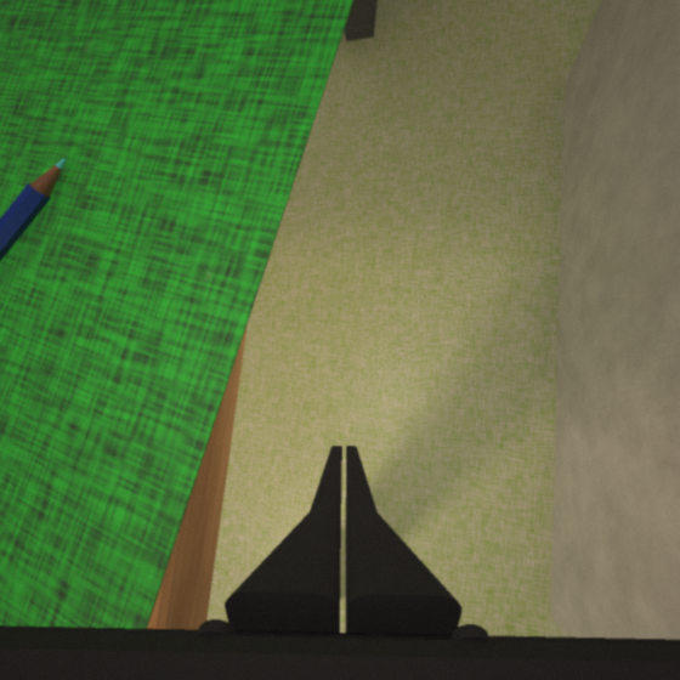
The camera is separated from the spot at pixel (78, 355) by 13.3 centimeters.
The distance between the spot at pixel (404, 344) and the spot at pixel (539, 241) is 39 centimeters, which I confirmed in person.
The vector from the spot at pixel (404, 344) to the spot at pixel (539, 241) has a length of 39 centimeters.
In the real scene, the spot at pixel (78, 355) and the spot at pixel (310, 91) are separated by 13.2 centimeters, point to point.
